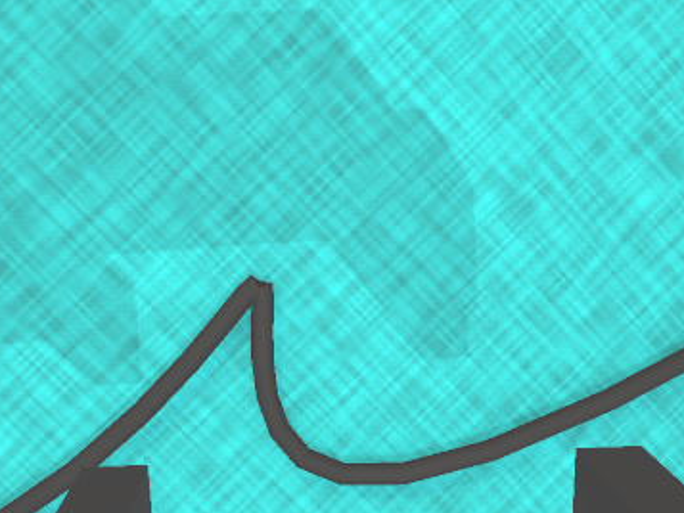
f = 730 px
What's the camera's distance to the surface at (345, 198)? Somewhere near 168 mm.
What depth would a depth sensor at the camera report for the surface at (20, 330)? Estimated at 159 mm.
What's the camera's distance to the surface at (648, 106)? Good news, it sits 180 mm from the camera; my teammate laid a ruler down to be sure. It's 180 mm away.
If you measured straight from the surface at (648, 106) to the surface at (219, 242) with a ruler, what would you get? It comes to 107 mm.
